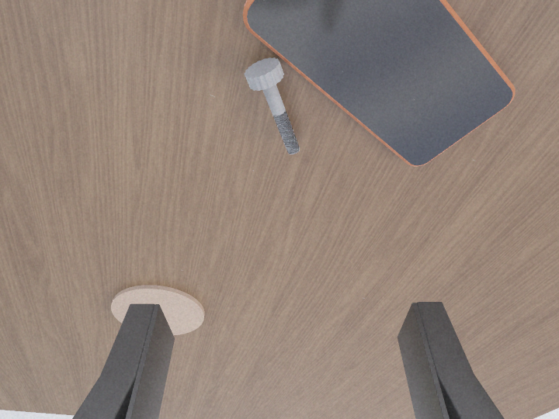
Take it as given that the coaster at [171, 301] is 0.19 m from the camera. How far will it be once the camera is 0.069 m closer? 0.121 m
